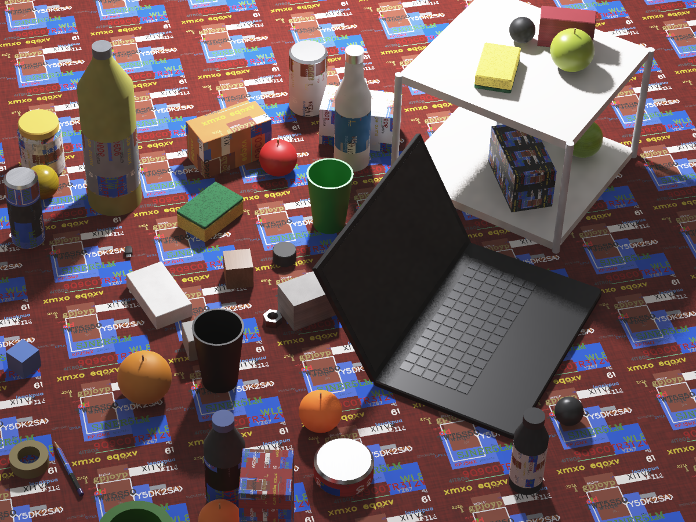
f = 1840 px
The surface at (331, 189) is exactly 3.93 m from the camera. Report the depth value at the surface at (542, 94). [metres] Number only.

3.92

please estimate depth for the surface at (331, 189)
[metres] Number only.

3.93

